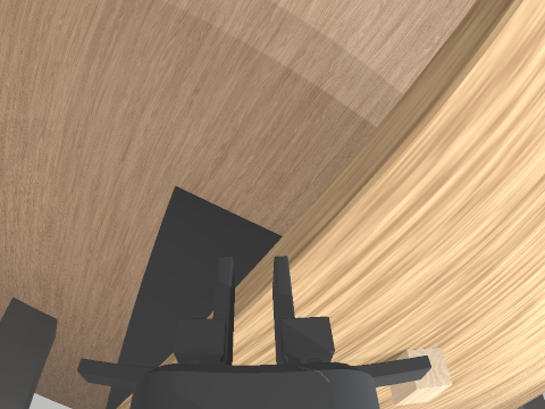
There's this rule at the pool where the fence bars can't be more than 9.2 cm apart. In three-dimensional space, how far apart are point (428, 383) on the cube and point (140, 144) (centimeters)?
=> 98.7 cm
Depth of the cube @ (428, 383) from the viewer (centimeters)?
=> 21.7 cm
